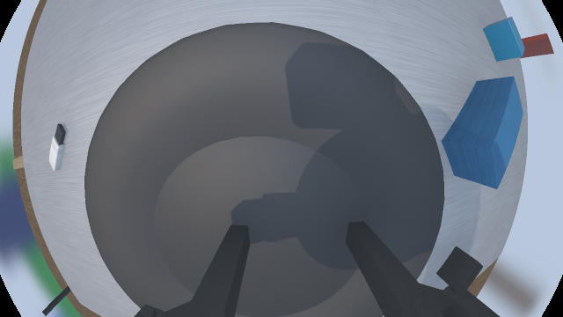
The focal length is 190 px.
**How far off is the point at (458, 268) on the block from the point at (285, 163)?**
~188 millimeters.

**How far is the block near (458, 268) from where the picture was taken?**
~97 millimeters.

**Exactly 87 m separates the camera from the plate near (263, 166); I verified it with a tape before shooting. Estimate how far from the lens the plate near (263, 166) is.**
It looks closer to 87 millimeters, so I'd double-check that 87 m.

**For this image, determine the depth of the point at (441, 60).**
~87 millimeters.

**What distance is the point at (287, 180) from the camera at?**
~88 millimeters.

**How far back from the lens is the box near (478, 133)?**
~67 millimeters.

